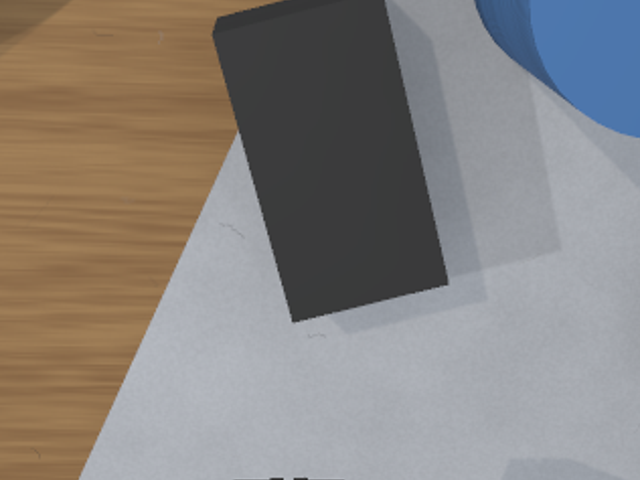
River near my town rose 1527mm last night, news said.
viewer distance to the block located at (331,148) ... 157mm
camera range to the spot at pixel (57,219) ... 178mm
